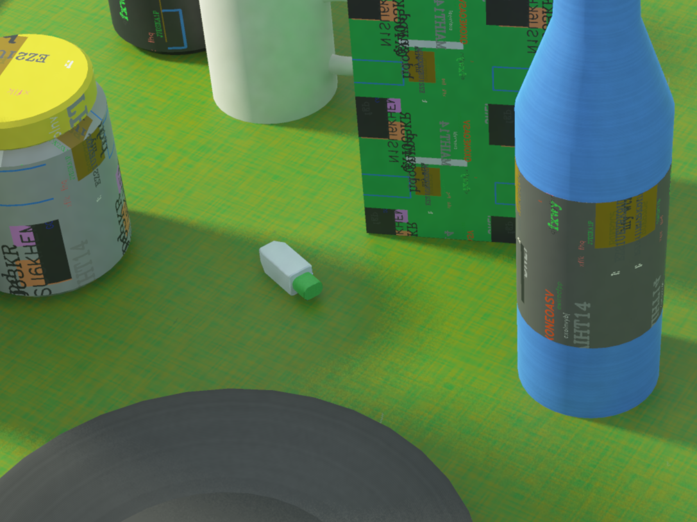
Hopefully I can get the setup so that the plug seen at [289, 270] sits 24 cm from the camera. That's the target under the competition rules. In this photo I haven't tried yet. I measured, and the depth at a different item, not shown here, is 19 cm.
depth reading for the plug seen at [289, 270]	80.2 cm
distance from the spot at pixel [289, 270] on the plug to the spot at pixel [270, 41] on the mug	13.7 cm
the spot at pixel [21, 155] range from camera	76.3 cm
